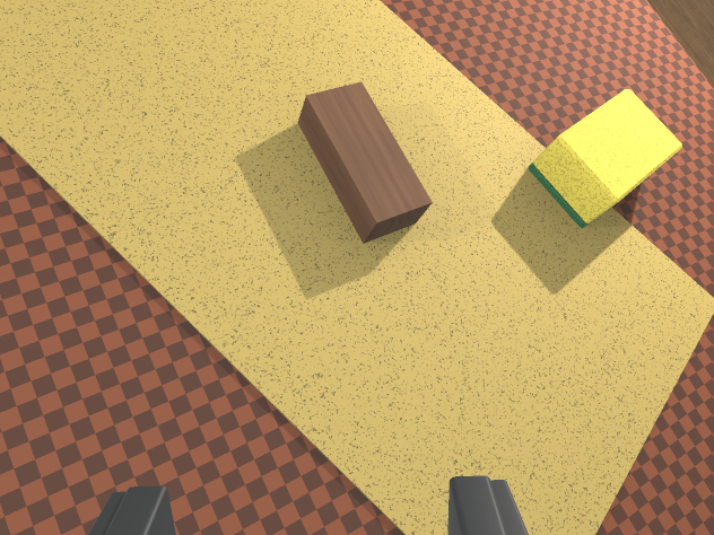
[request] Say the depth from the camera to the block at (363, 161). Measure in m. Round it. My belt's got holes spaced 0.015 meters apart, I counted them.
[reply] The depth of the block at (363, 161) is 0.36 meters.
